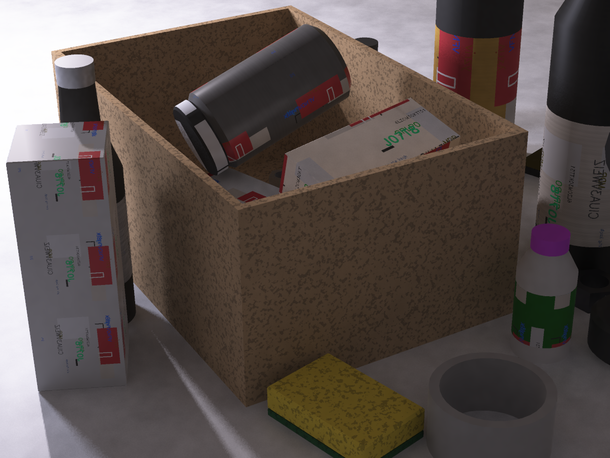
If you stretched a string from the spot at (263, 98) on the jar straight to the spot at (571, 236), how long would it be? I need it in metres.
0.295 m.
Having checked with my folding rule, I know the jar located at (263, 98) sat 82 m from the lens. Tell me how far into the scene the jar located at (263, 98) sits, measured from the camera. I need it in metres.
Roughly 1.016 m. The 82 m figure must have the wrong number or unit.
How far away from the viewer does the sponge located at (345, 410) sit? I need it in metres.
0.869 m.
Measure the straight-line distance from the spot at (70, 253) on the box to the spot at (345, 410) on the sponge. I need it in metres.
0.232 m.
